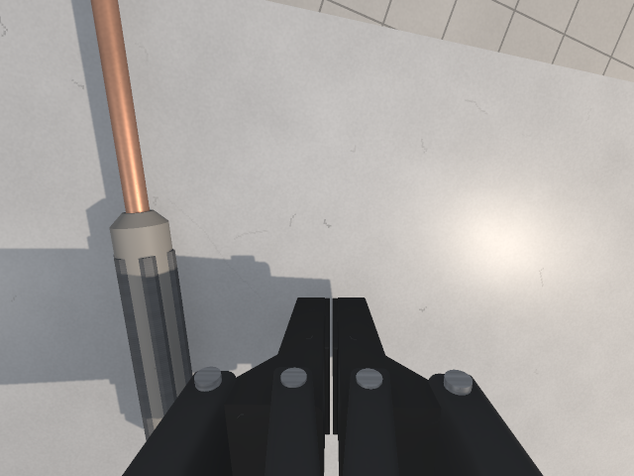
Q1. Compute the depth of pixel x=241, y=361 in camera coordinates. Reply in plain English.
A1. Around 4.2 inches.

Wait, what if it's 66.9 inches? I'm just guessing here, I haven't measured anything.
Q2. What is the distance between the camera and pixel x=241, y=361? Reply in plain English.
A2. Pixel x=241, y=361 sits about 4.2 inches away.

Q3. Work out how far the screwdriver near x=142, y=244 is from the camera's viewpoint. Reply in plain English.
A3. 3.3 inches, roughly.

